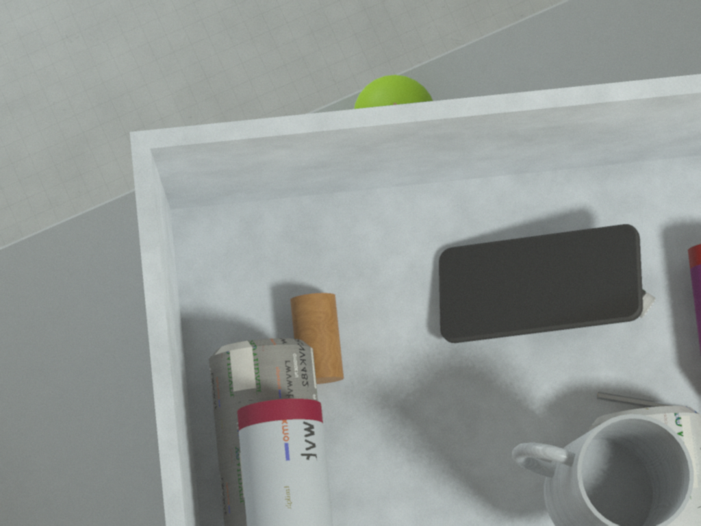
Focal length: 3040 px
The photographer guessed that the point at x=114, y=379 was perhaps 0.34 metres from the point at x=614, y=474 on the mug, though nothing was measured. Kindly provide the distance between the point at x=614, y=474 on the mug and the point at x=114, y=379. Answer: Roughly 0.39 metres.
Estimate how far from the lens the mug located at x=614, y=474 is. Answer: Roughly 2.17 metres.
